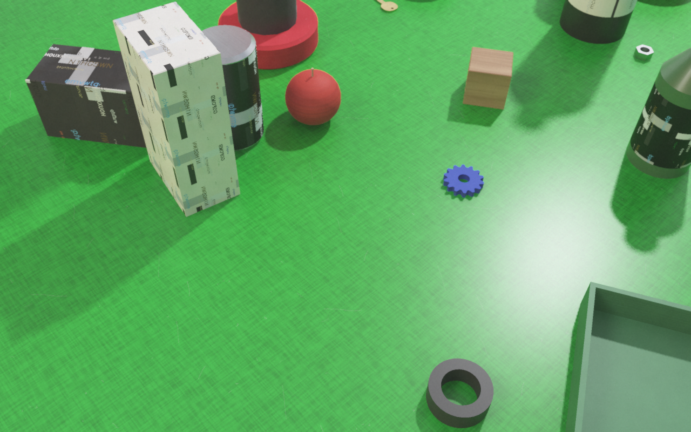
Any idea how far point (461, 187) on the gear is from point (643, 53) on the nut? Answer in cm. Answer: Roughly 35.4 cm.
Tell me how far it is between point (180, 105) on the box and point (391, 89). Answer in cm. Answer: It comes to 31.6 cm.
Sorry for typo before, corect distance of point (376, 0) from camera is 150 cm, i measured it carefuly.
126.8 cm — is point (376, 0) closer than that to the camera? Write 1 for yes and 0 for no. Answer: 0
